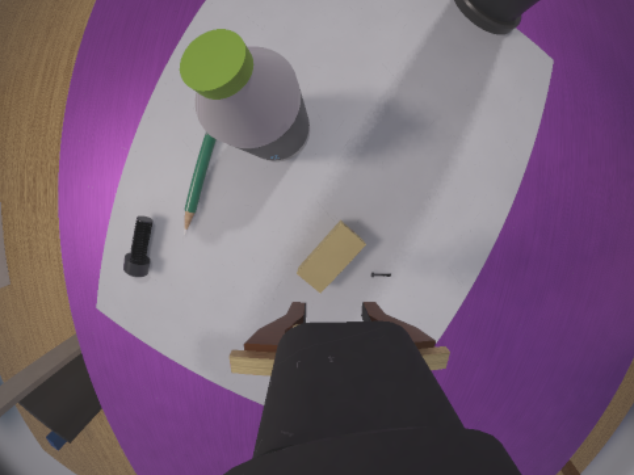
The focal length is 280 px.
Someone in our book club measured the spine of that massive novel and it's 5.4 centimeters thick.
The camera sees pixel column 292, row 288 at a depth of 27.4 centimeters.
